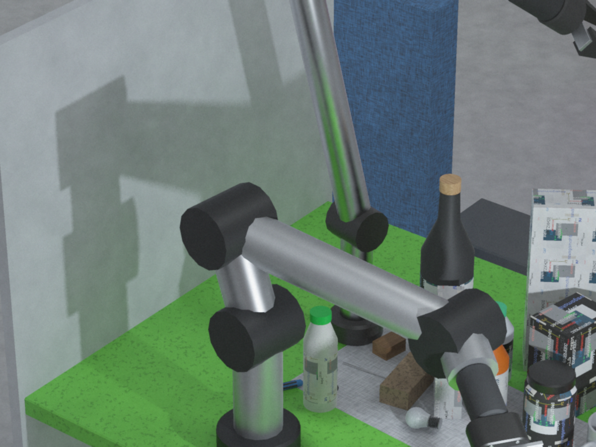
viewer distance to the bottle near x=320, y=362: 2.98 m
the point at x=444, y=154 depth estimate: 4.28 m
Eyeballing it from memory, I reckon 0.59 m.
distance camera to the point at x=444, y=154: 4.28 m
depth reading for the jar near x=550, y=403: 2.87 m
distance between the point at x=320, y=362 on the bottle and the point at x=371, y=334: 0.2 m
